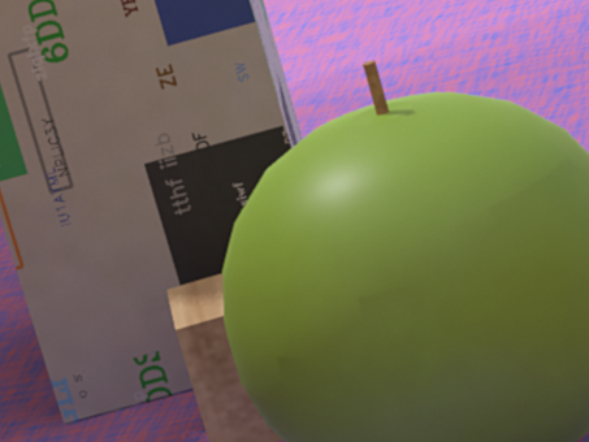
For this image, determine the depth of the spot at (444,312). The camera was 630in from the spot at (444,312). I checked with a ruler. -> Roughly 27.6in. The 630in figure must have the wrong number or unit.
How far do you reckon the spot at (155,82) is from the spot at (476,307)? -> approx 5.8in
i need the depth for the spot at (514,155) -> Roughly 28.1in from the viewpoint.
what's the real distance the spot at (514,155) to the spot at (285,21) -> Roughly 17.3in in a straight line.
